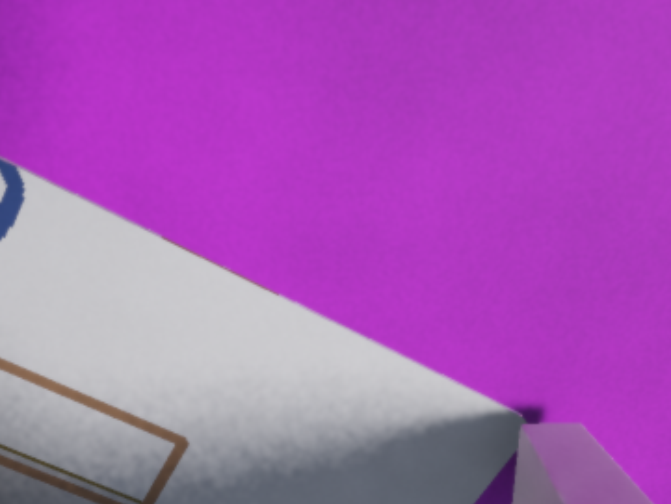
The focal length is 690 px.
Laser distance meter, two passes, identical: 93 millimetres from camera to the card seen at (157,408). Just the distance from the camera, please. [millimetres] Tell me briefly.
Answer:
The camera is separated from the card seen at (157,408) by 93 millimetres.
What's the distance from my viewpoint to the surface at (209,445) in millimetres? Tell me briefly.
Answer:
Relative to the camera, the surface at (209,445) sits at a depth of 96 millimetres.
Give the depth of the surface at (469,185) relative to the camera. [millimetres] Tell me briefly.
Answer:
The surface at (469,185) has a depth from the camera of 86 millimetres.
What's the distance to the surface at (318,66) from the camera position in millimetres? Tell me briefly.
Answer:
The surface at (318,66) has a depth from the camera of 80 millimetres.
